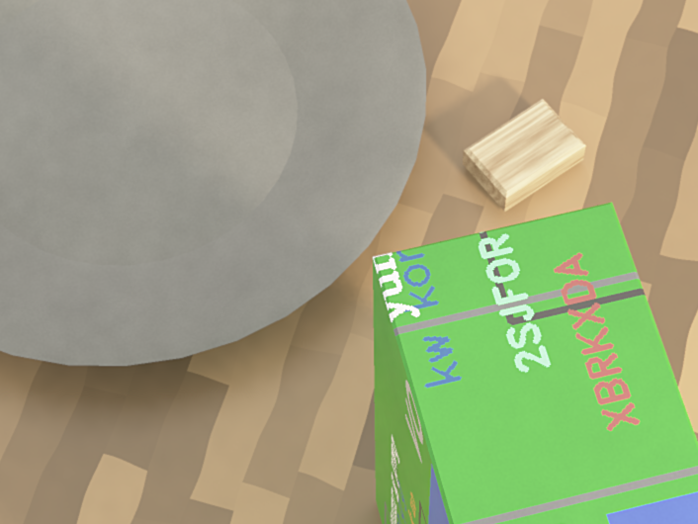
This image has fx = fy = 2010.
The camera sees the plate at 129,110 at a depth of 27 in.
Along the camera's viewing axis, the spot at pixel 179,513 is 25 in out.
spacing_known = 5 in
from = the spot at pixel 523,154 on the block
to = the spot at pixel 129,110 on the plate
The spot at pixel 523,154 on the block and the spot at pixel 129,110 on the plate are 5 in apart.
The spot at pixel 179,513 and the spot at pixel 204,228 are 4 in apart.
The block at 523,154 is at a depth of 25 in.
